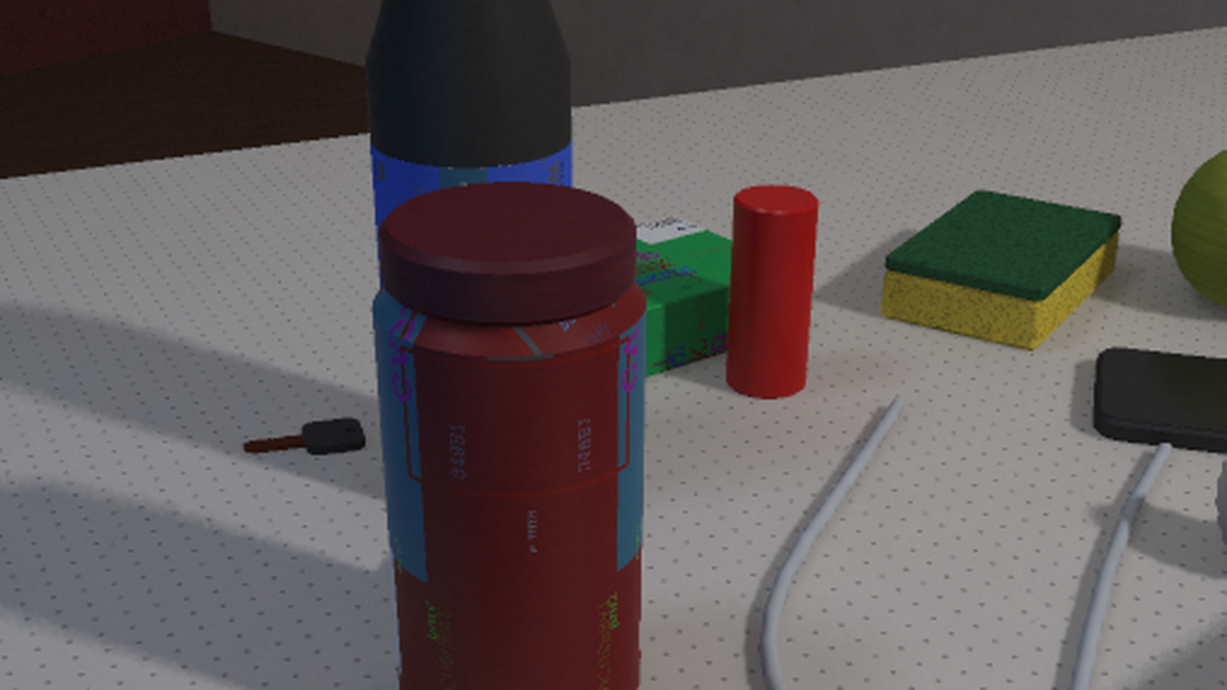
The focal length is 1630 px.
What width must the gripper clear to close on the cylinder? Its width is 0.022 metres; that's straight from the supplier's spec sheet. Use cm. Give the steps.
Actual size: about 2.2 cm, as given
So the width is 2.2 cm.
